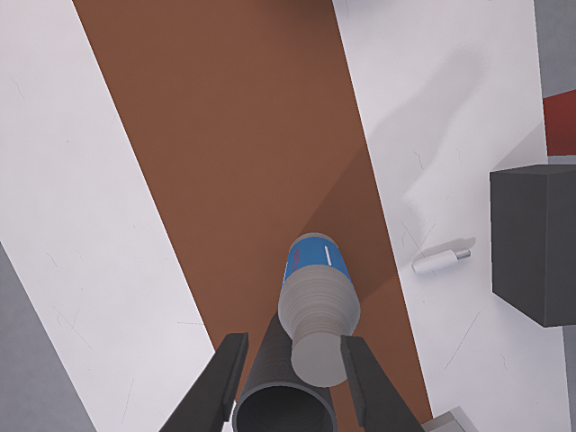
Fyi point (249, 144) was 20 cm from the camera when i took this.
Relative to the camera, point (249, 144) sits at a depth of 20 cm.
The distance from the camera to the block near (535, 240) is 16 cm.
